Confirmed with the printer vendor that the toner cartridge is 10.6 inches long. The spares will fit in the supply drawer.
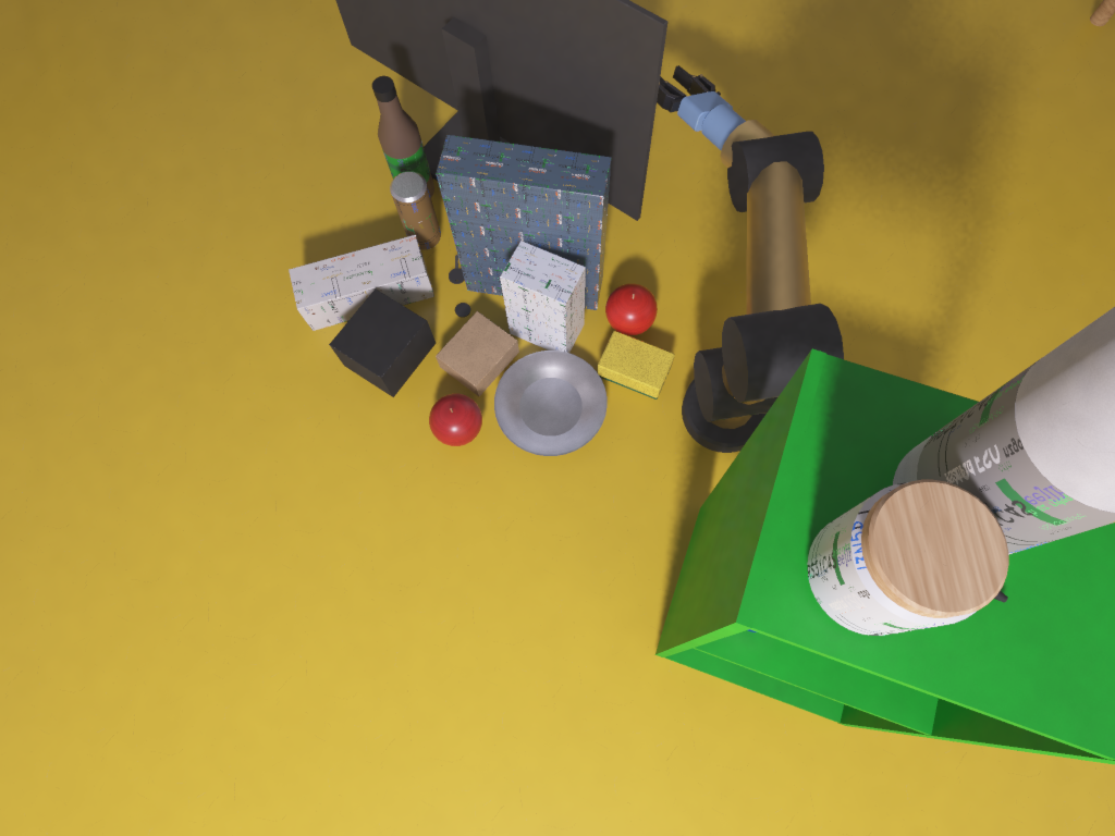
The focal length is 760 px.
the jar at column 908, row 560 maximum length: 4.6 inches.
